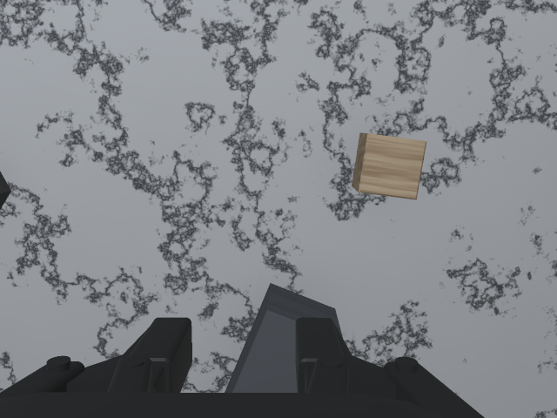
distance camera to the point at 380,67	345 millimeters.
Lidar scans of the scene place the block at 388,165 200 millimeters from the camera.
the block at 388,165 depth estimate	200 millimeters.
